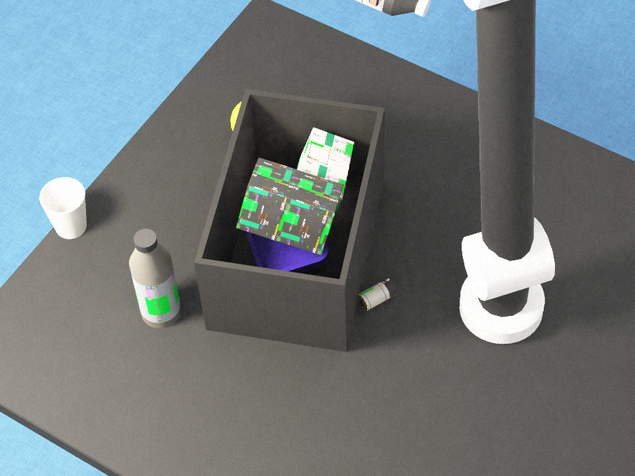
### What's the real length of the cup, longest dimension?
approximately 0.09 m

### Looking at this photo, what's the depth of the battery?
approximately 2.06 m

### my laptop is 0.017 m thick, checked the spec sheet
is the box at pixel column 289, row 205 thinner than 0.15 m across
yes

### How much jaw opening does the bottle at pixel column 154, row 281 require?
approximately 0.05 m

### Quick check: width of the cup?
approximately 0.06 m

